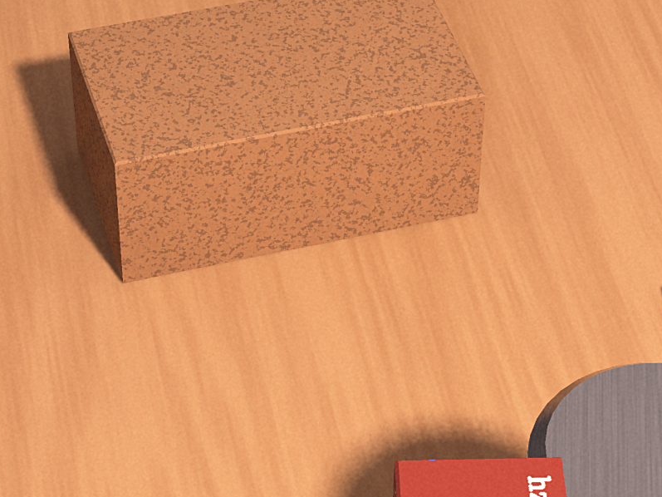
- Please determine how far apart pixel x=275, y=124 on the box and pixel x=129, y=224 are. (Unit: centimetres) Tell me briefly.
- Looks like 5.7 cm.
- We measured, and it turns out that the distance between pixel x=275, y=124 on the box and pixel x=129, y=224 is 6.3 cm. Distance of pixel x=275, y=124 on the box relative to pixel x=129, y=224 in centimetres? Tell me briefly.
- 6.3 cm
